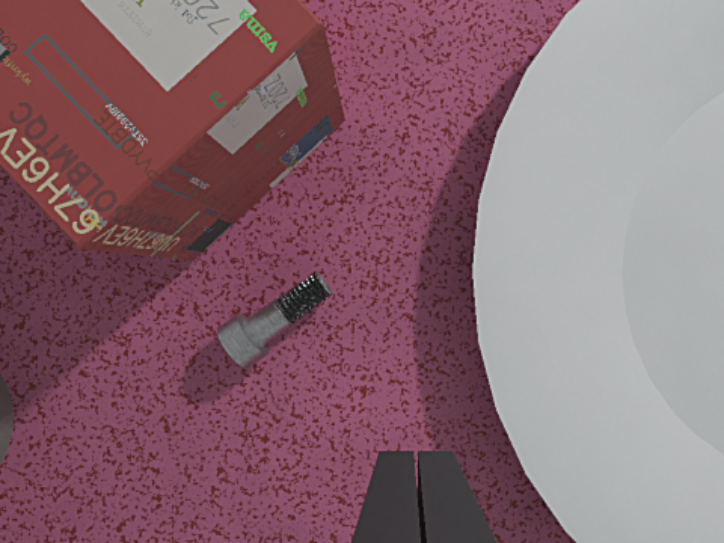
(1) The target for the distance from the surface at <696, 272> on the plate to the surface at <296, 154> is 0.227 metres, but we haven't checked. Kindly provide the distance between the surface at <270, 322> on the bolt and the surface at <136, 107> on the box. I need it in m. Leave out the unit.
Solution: 0.071
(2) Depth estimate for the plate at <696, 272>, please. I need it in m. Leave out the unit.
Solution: 0.159
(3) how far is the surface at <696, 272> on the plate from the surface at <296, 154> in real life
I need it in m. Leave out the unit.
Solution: 0.133
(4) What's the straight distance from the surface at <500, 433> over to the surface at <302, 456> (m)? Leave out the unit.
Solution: 0.064
